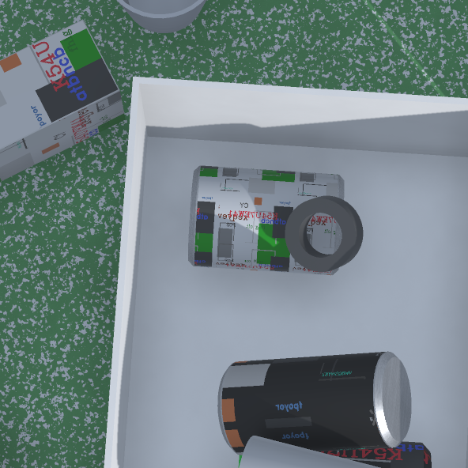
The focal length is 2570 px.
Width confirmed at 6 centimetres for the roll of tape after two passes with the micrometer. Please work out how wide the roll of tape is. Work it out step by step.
Real span ≈ 6.0 cm (given)
So the width is 6.0 cm.
